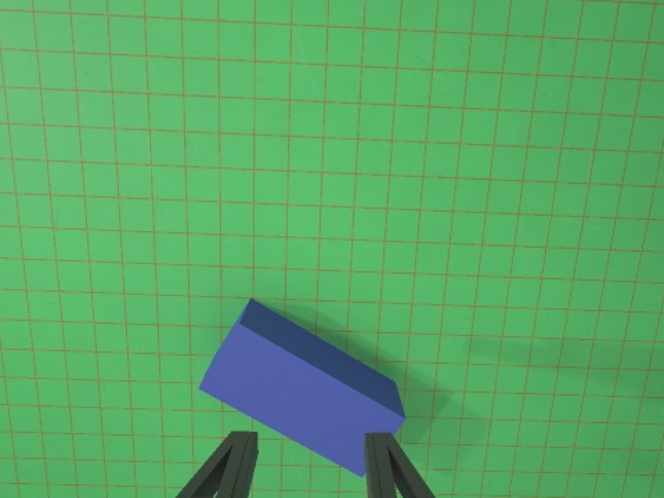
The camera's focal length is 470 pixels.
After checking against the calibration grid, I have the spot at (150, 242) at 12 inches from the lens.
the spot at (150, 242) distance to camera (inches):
12
